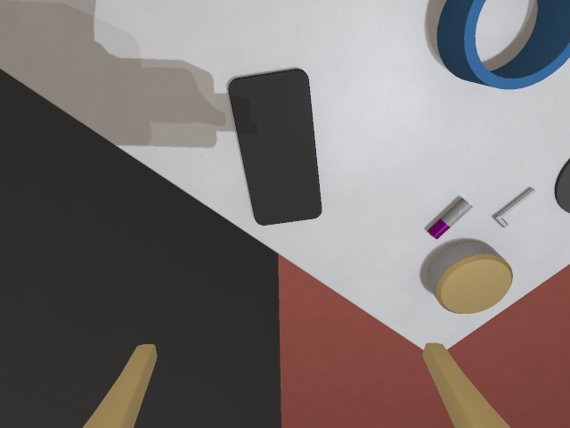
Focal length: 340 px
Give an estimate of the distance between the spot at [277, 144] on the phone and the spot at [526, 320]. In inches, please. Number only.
63.8
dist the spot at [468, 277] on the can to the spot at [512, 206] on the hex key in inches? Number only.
3.5
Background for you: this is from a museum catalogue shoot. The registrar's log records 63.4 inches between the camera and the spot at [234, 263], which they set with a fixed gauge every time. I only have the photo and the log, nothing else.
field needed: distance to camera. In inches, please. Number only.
63.4
